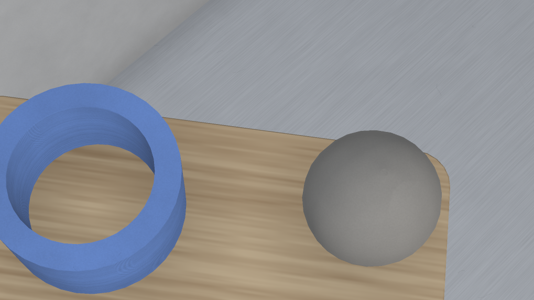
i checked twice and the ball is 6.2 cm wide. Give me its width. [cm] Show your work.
Actual size = 6.2 cm, as given
No estimate is needed, so the answer is 6.2 cm.
